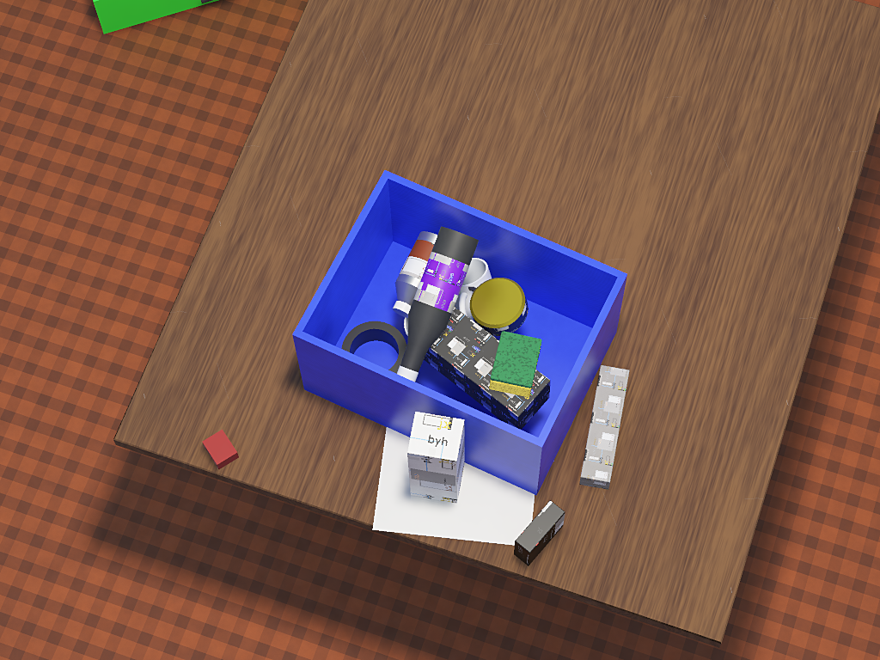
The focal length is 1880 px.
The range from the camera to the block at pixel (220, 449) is 2.88 m.
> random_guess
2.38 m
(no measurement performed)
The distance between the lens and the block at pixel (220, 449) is 2.88 m.
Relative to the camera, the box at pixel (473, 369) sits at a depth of 2.78 m.
